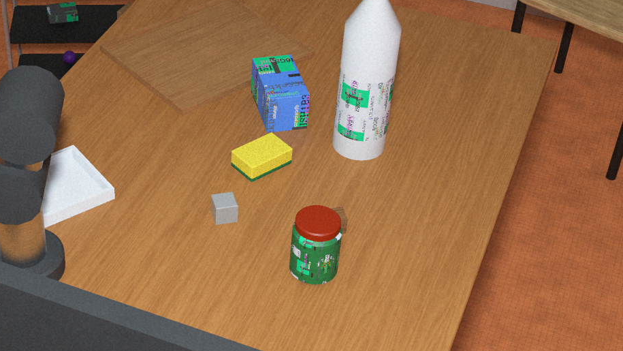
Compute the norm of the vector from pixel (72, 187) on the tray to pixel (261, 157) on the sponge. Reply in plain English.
Measured in 3D, the distance from pixel (72, 187) on the tray to pixel (261, 157) on the sponge is 1 foot.

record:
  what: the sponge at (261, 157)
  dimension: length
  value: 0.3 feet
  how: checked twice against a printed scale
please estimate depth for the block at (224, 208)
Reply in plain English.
The z-distance from the camera to the block at (224, 208) is 5.4 feet.

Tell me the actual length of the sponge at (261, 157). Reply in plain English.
The longest visible dimension of the sponge at (261, 157) is 0.3 feet.

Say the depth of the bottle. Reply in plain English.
Measured from the camera, the bottle is 5.5 feet away.

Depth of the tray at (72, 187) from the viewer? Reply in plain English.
Measured from the camera, the tray at (72, 187) is 5.7 feet away.

